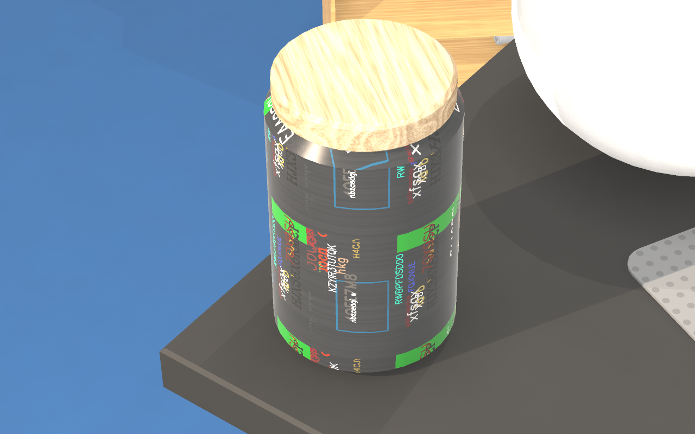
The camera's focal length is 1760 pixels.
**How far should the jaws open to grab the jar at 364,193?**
8.6cm.

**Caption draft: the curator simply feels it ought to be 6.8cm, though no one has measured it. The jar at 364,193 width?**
8.6cm.

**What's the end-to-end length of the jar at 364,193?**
16.3cm.

